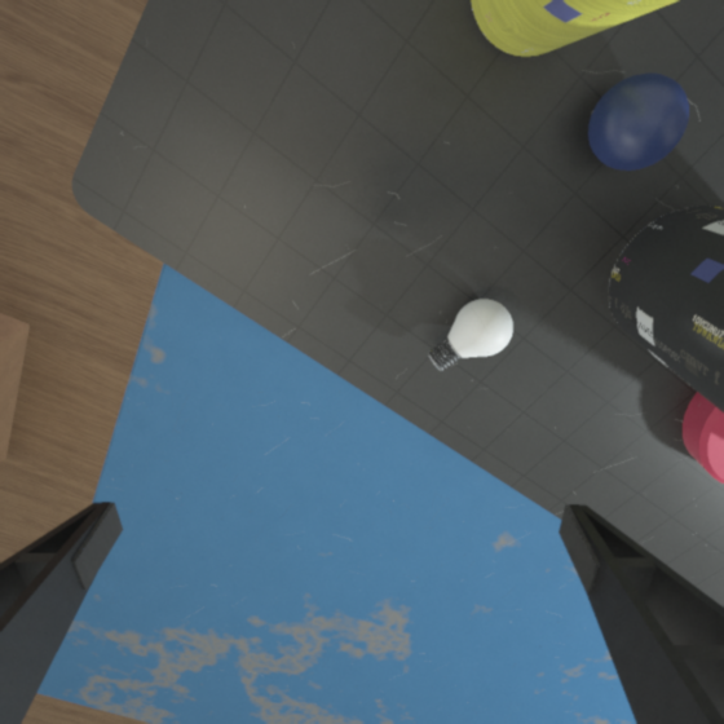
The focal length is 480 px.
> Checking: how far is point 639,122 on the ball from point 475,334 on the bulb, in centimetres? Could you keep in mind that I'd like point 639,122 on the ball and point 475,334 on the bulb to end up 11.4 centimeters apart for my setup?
10.9 cm
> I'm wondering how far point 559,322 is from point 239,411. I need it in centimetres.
19.7 cm
